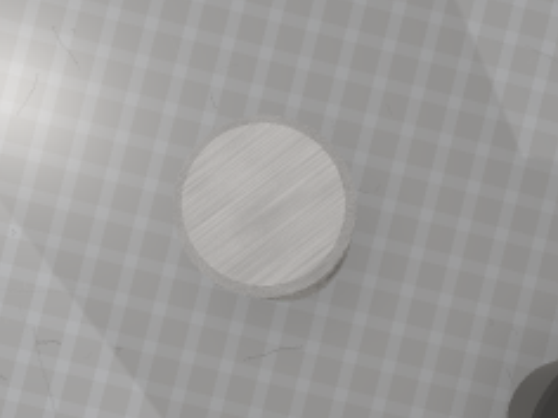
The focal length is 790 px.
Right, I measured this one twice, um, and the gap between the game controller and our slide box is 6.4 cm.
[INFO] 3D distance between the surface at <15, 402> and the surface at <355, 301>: 17.9 cm
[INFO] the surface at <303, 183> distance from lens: 28.6 cm
